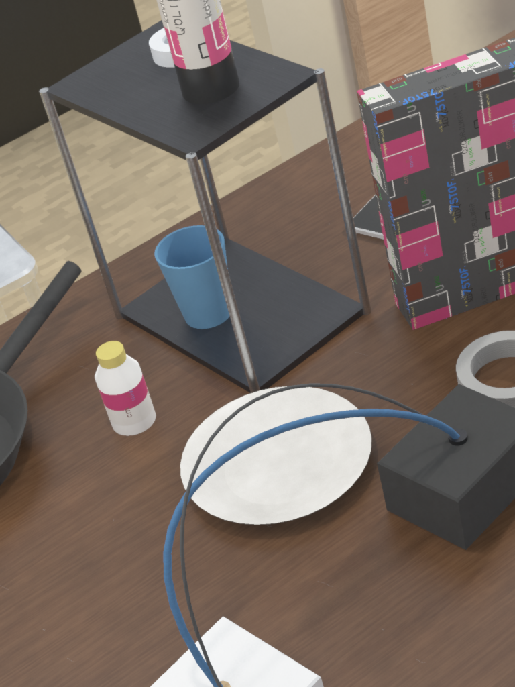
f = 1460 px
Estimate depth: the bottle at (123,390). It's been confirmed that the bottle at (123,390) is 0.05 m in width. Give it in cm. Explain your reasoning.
Real size = 5.0 cm (your figure)
Opposite edges: (100, 395), (144, 380)
Size in pixels = √((144 - 100)² + (395 - 380)²) = 46 px
Depth = focal length × real size / size in pixels = 1460 × 5.0 / 46 = 158.7 cm
